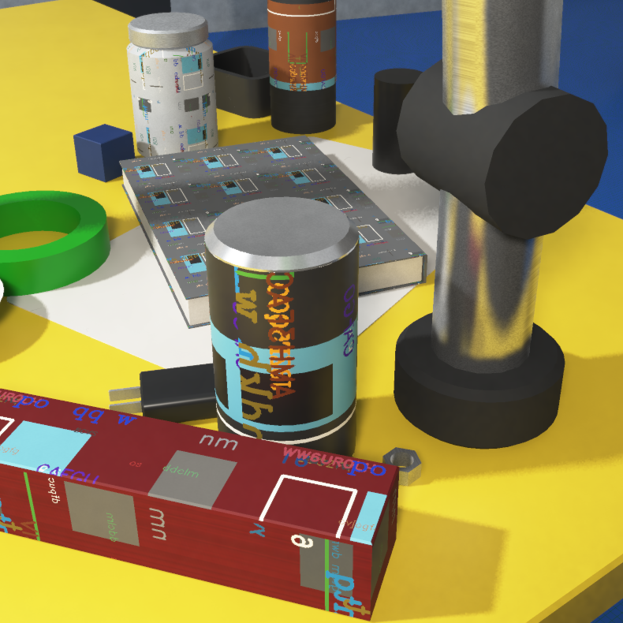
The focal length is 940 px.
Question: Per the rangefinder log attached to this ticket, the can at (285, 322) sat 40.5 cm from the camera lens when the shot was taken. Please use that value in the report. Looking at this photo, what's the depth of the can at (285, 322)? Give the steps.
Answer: Distance from the camera ~ 40.5 cm (your figure)
Answer: 40.5 cm
